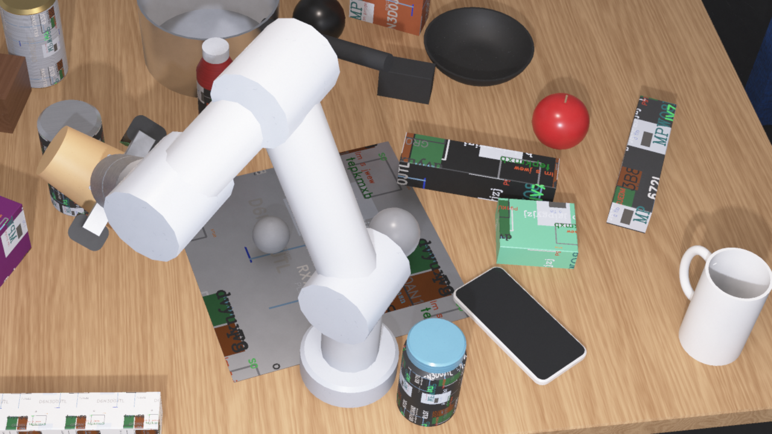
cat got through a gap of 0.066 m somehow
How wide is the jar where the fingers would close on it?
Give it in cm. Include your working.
Depth ≈ 122.2 cm
Edge pixels: (400, 366), (462, 378)
Apparent size = √((462 - 400)² + (378 - 366)²) = 63 px
Focal length ≈ 1290 px
True size = depth × apparent size / focal length = 122.2 × 63 / 1290 = 6.0 cm
